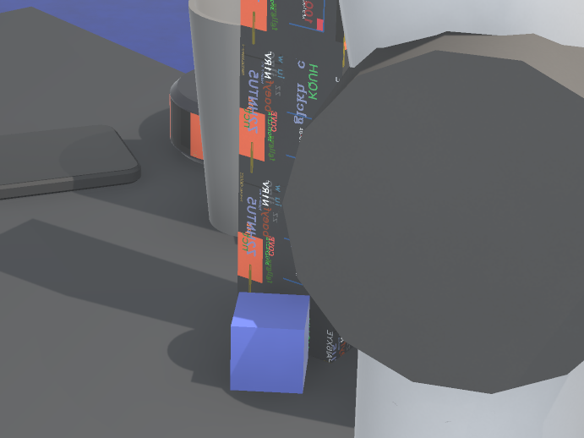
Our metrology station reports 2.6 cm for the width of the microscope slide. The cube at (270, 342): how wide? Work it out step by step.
Distance from the camera ≈ 66.0 cm
Edges: (231, 340), (308, 344)
Span in pixels = √((308 - 231)² + (344 - 340)²) = 77 px
Focal length ≈ 1620 px
Real span = distance from the camera × span in pixels / focal length = 66.0 × 77 / 1620 = 3.1 cm
